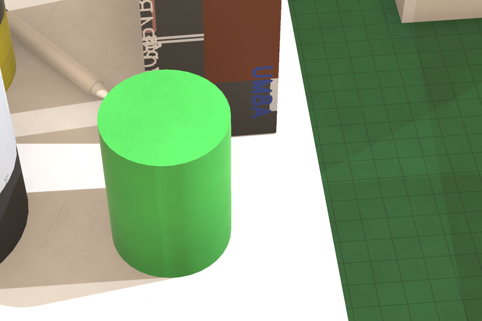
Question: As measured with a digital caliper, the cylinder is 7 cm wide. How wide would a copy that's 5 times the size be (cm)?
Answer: It works out to 35 cm.

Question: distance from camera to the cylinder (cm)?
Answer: Depth: 60 cm.

